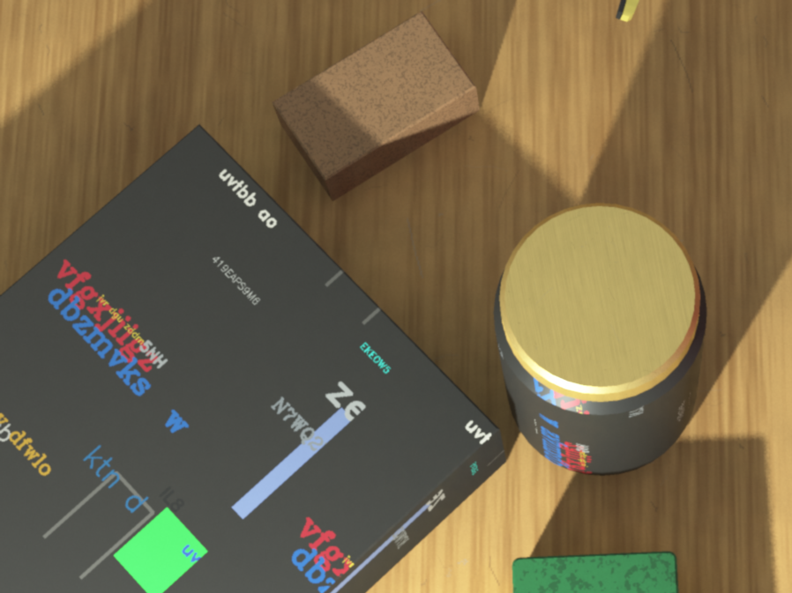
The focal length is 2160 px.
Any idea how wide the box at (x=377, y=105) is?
About 4.9 cm

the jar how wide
About 7.7 cm

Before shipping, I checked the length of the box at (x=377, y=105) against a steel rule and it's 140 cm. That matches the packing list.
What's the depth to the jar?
About 78.7 cm

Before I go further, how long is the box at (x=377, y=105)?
Roughly 7.8 cm. The 140 cm figure must have the wrong number or unit.

